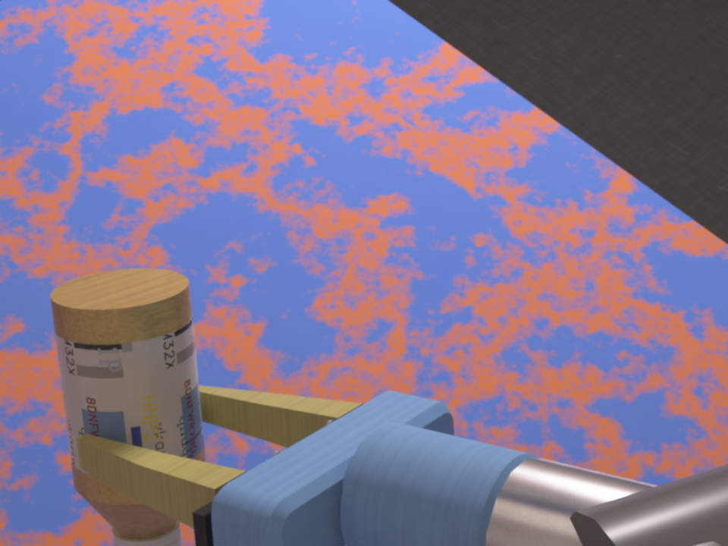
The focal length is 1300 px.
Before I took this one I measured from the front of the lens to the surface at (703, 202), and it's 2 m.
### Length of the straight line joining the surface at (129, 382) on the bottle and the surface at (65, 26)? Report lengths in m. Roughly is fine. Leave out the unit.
0.57

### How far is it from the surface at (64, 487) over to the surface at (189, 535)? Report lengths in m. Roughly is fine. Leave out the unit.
0.09

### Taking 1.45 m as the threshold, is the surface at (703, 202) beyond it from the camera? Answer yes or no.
yes

